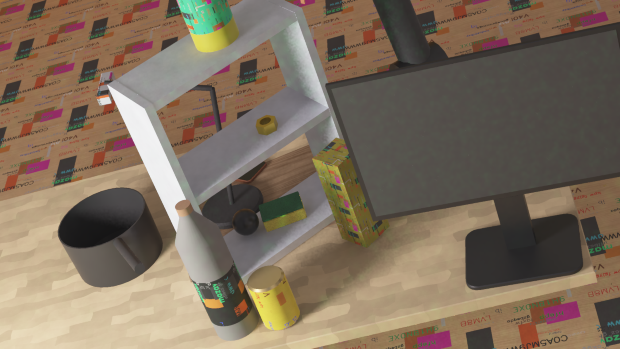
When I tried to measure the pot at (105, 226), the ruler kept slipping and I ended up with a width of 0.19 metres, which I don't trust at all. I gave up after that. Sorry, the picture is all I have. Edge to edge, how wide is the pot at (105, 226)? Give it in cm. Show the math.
Distance ≈ 279.7 cm
Edge pixels: (70, 258), (152, 217)
Size in the image = √((152 − 70)² + (258 − 217)²) = 92 px
Focal length ≈ 1310 px
Actual size = distance × size in the image ÷ focal length = 279.7 × 92 ÷ 1310 = 19.6 cm
